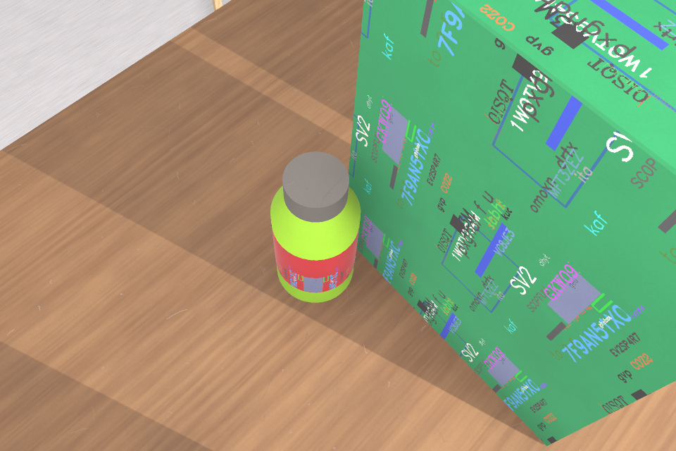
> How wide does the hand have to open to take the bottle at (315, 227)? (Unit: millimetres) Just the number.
41
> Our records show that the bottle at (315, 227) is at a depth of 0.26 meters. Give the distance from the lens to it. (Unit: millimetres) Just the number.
260
